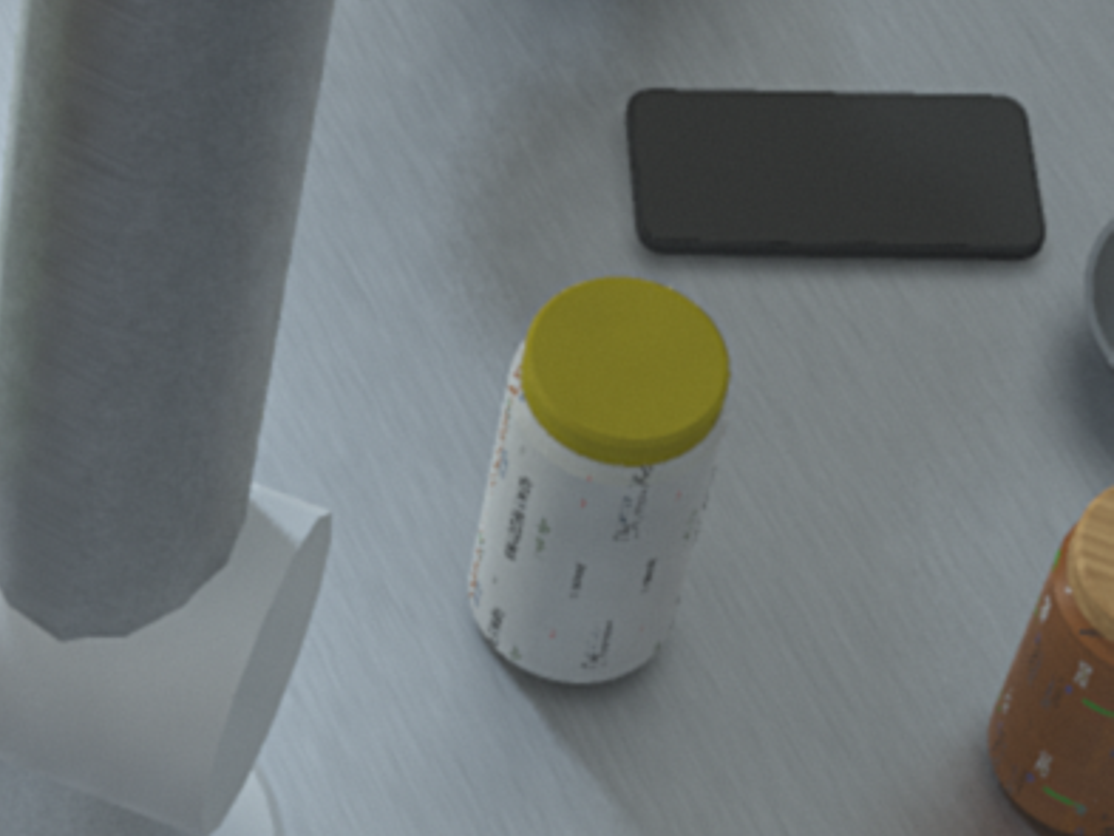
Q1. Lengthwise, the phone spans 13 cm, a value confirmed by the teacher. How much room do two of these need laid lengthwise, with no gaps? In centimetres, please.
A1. 26 cm

